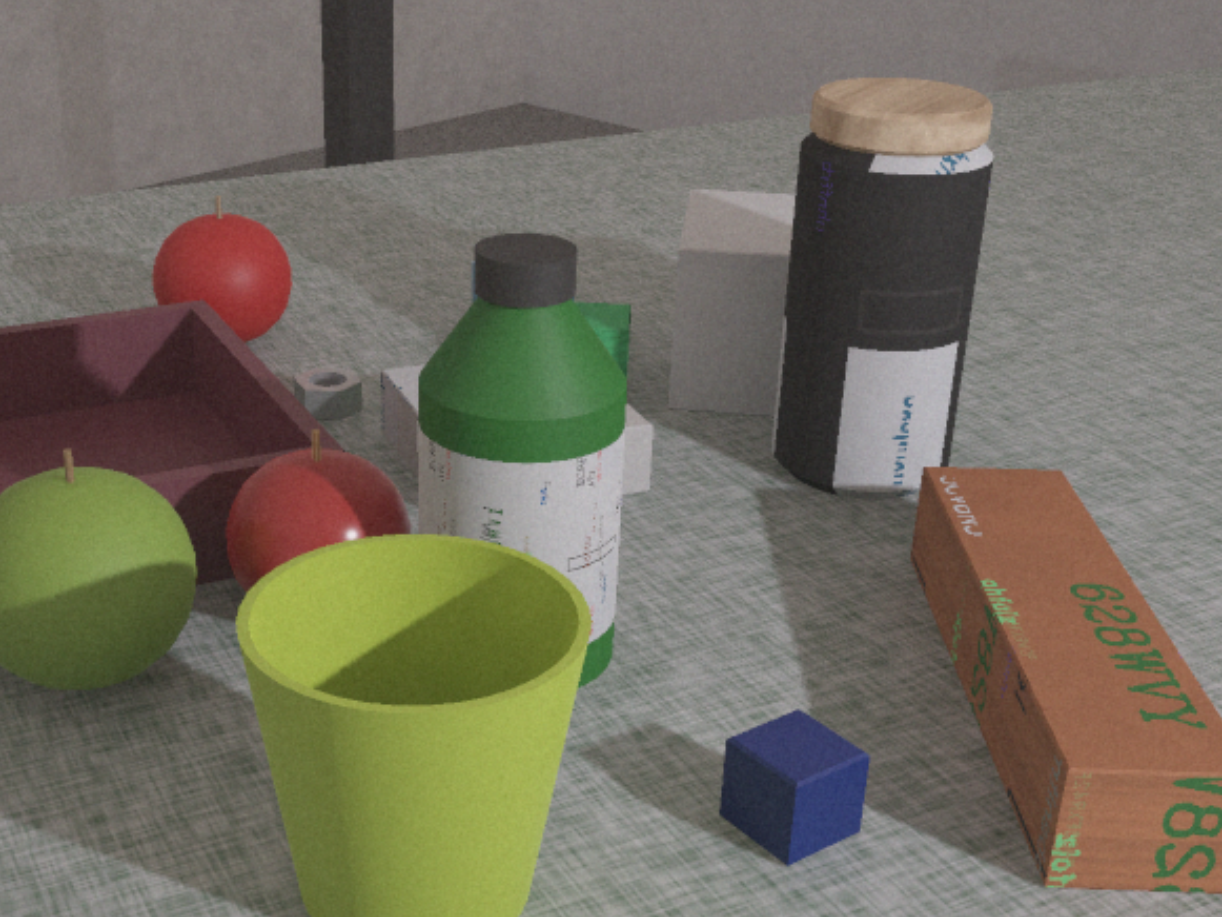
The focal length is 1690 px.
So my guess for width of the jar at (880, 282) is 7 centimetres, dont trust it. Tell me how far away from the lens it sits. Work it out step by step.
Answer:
Real size ≈ 6.6 cm
Opposite edges: (790, 274), (971, 300)
Apparent size = √((971 - 790)² + (300 - 274)²) = 183 px
Distance from the camera = focal length · real size / apparent size = 1690 · 6.6 / 183 = 61.0 cm
